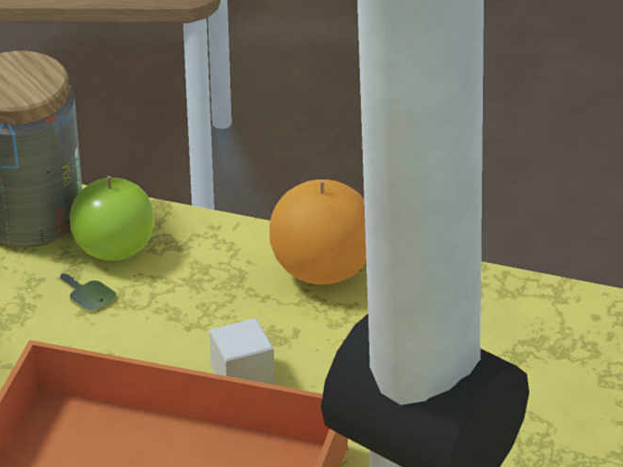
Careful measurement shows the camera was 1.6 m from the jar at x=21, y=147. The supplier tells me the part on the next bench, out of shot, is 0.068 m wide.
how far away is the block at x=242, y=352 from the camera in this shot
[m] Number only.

1.52

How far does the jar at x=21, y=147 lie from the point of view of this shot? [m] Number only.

1.6

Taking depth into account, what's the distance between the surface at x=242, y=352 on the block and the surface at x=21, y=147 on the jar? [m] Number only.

0.23

